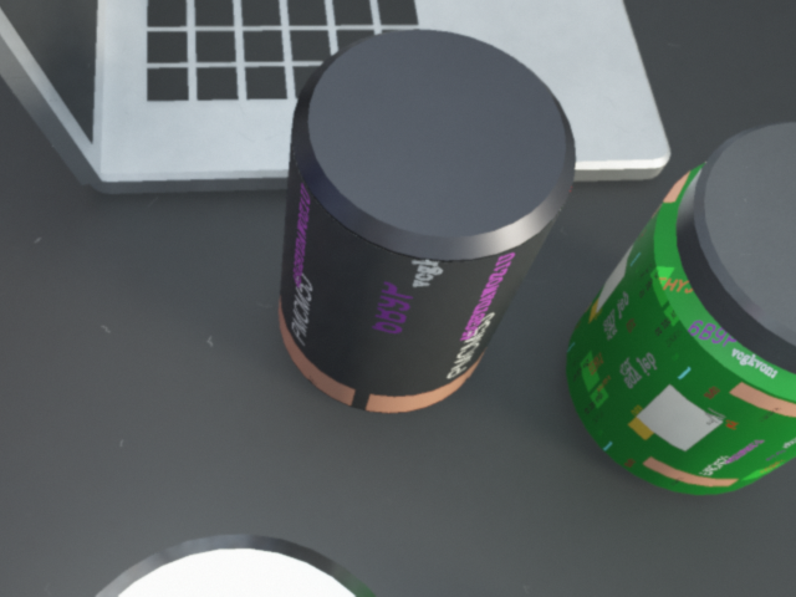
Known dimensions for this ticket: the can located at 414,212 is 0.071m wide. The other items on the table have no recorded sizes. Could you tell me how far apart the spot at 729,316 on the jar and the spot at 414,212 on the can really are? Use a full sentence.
From the spot at 729,316 on the jar to the spot at 414,212 on the can it is 0.083m.
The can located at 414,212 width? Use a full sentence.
The width across the can located at 414,212 works out to 0.071m.
